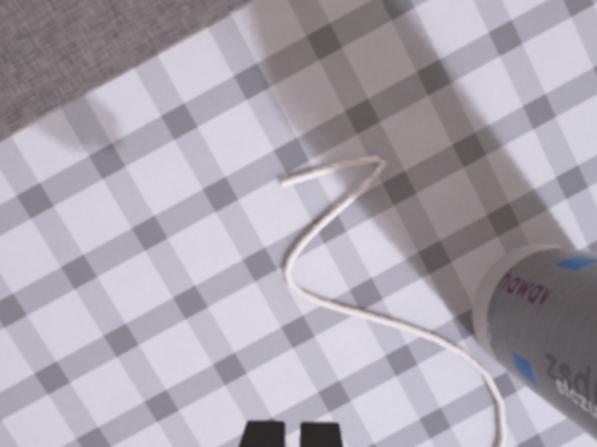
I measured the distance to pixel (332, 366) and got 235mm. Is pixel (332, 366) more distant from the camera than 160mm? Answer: Yes.
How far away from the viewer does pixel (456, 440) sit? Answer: Depth: 240mm.
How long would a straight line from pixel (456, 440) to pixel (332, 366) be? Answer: 76mm
